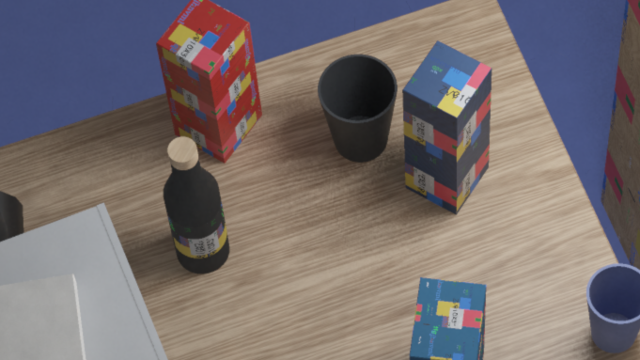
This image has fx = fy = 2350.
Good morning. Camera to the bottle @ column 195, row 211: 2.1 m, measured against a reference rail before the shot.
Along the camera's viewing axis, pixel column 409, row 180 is 2.22 m out.
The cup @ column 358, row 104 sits 2.26 m from the camera.
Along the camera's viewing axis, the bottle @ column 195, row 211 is 2.1 m out.
